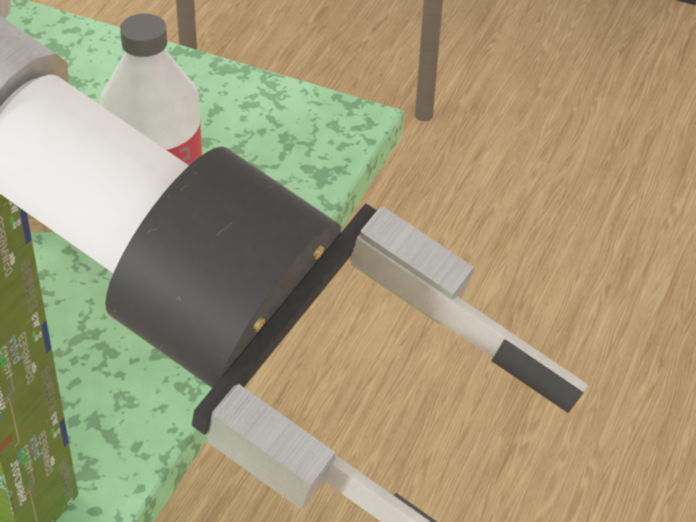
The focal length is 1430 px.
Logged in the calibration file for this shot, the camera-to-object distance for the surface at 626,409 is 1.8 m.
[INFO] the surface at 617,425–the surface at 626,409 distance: 0.03 m
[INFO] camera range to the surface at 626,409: 1.8 m
